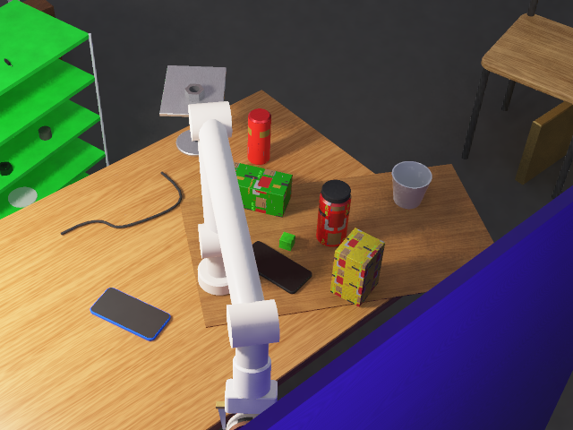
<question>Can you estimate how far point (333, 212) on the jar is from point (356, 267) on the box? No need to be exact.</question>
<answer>0.16 metres</answer>
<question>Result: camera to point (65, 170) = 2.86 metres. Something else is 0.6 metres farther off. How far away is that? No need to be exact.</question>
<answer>3.46 metres</answer>
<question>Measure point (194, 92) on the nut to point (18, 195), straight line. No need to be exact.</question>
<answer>1.03 metres</answer>
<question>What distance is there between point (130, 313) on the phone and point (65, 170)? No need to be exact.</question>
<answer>1.23 metres</answer>
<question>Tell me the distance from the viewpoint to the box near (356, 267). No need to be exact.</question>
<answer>1.72 metres</answer>
